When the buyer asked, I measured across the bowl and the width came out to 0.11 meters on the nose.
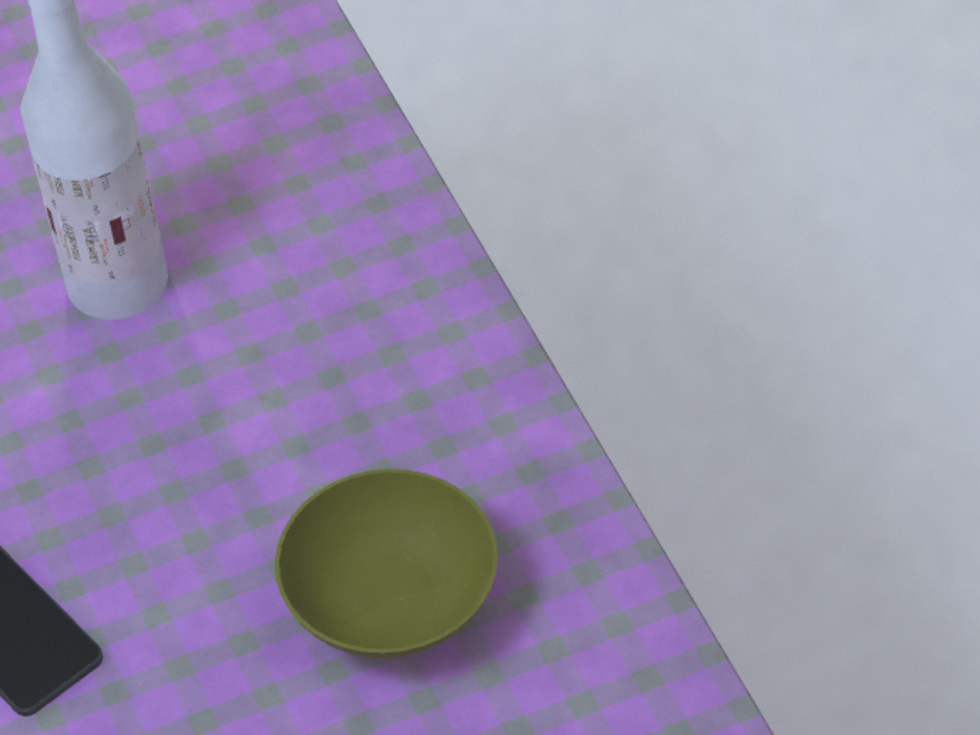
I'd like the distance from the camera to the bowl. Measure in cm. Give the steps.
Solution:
Physical span ≈ 11.0 cm (your figure)
Endpoints: (292, 515), (479, 609)
Span in pixels = √((479 - 292)² + (609 - 515)²) = 209 px
Focal length ≈ 2710 px
Depth = focal length · physical span / span in pixels = 2710 · 11.0 / 209 = 142.6 cm
